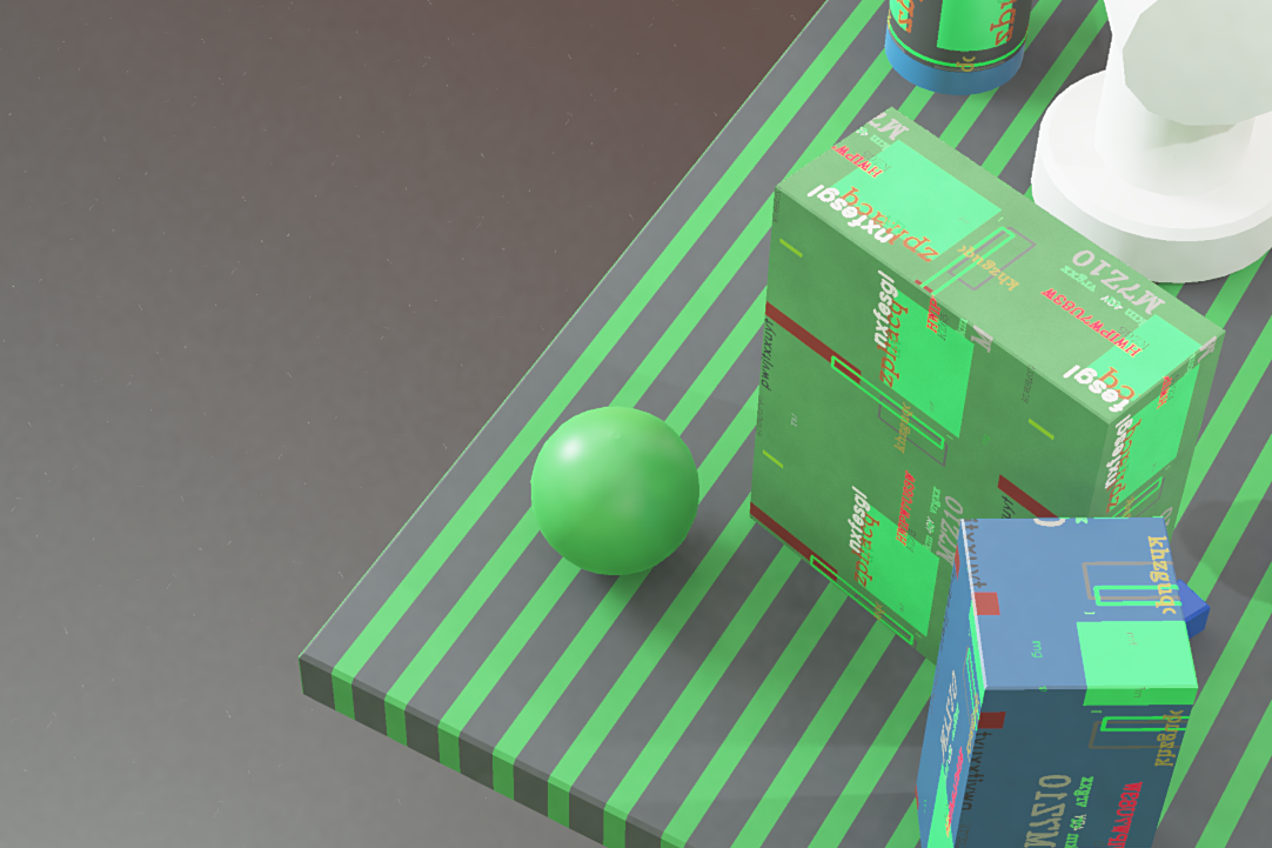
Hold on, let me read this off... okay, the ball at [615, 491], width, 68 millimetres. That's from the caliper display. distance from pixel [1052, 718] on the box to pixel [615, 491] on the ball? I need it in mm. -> 243
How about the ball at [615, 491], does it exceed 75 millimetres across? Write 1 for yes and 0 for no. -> 0
